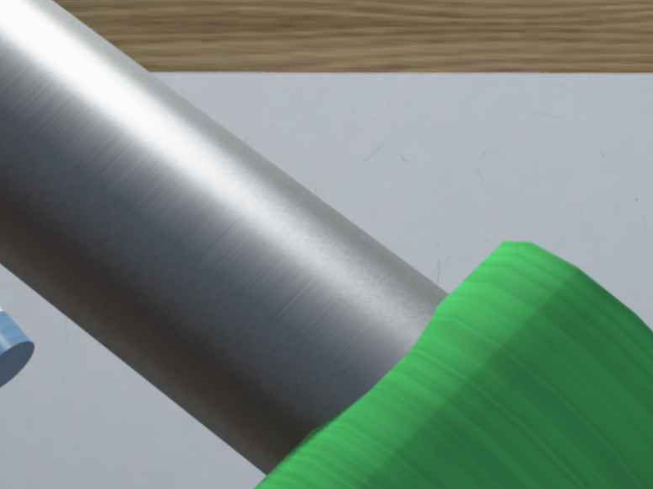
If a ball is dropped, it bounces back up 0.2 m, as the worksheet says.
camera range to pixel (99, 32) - 3 m
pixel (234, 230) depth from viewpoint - 1.4 m
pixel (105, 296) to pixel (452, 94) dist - 0.8 m
